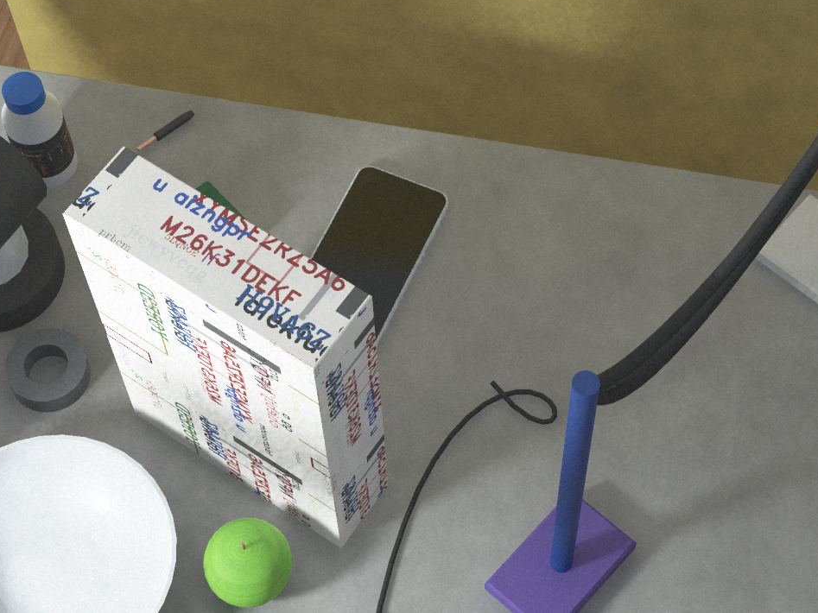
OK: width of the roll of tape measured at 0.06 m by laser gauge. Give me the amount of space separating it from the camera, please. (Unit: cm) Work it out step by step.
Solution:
Real size = 6.0 cm (as stated)
Opposite edges: (10, 385), (86, 354)
Size in pixels = √((86 - 10)² + (385 - 354)²) = 82 px
Focal length ≈ 1860 px
Distance from the camera = focal length · real size / size in pixels = 1860 · 6.0 / 82 = 136.1 cm
